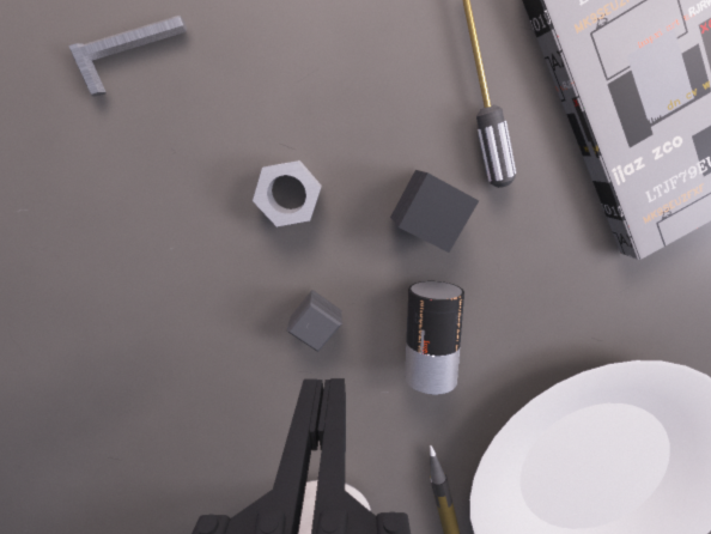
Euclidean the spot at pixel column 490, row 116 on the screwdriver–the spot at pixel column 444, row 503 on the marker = 0.27 meters
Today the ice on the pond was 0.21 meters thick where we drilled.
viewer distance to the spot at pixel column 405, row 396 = 0.27 meters
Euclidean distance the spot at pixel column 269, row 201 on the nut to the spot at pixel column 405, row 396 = 0.16 meters
